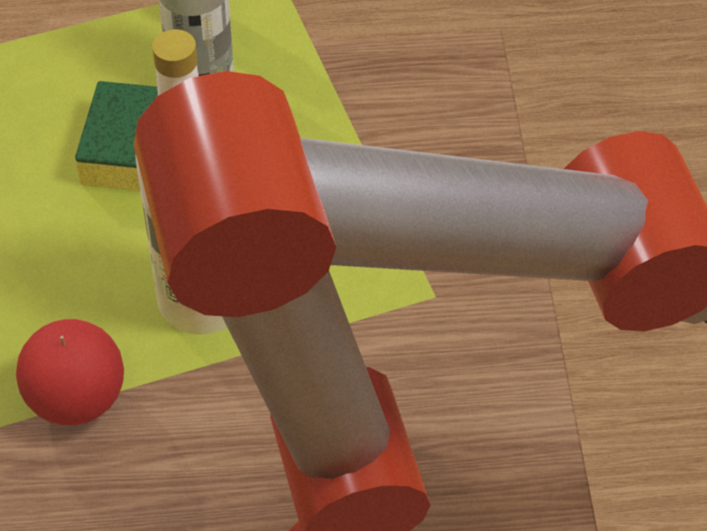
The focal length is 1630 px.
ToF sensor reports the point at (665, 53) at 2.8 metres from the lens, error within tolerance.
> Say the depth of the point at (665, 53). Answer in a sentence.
It's 2.8 metres.
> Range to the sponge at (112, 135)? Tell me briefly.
Depth: 1.4 metres.
